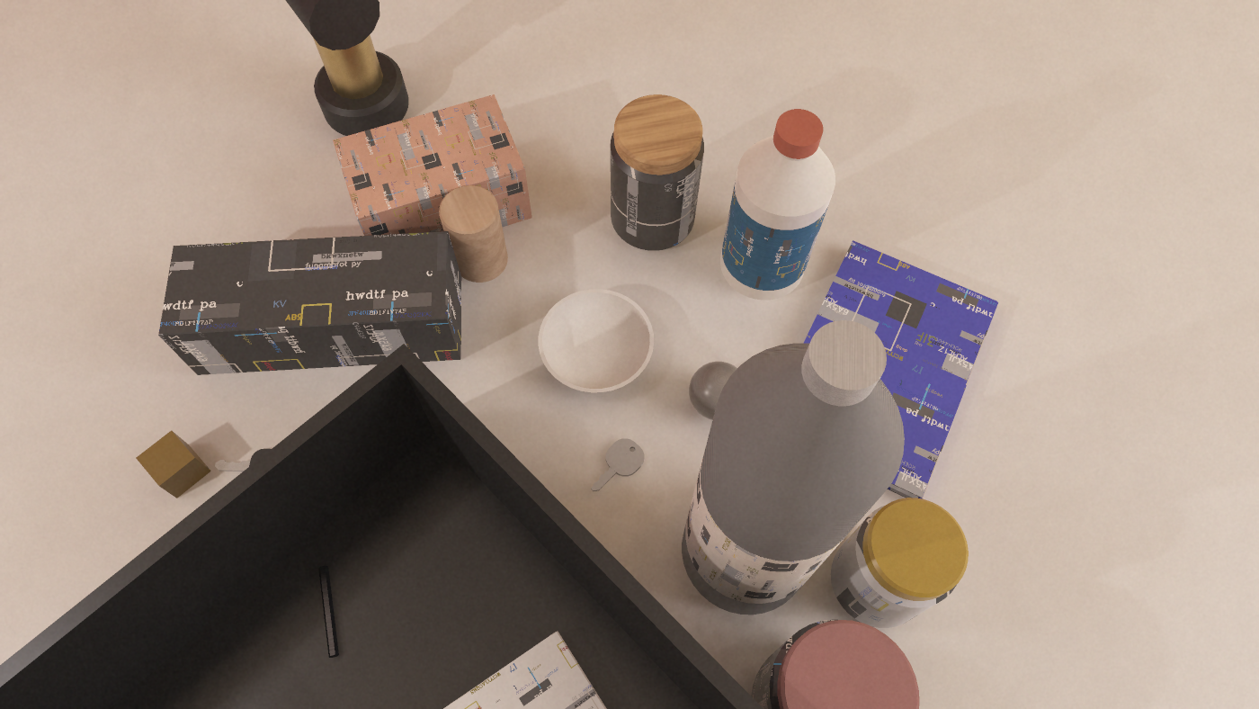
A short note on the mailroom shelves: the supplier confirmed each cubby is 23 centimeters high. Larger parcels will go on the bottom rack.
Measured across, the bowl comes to 8.5 centimeters.
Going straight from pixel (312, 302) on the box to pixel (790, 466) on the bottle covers 38.9 centimeters.
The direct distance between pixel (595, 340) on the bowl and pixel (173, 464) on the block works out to 30.6 centimeters.
